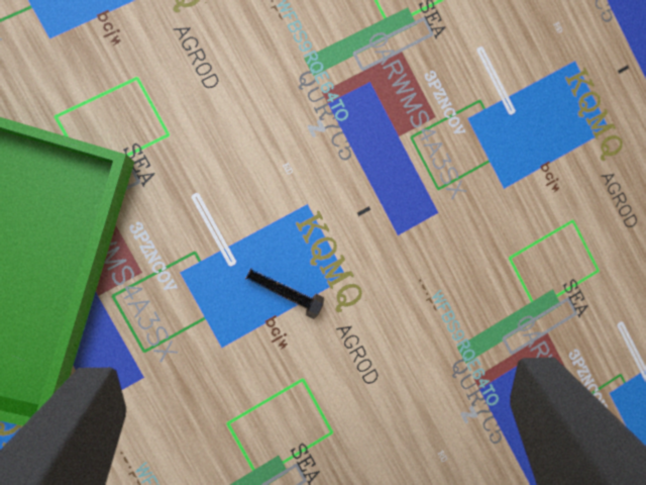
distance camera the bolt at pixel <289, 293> 30.5 cm
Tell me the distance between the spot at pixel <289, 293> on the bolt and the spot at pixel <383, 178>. 9.1 cm
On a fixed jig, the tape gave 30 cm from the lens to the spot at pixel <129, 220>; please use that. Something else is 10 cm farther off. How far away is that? 40 cm
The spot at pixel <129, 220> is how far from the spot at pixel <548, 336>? 26.5 cm
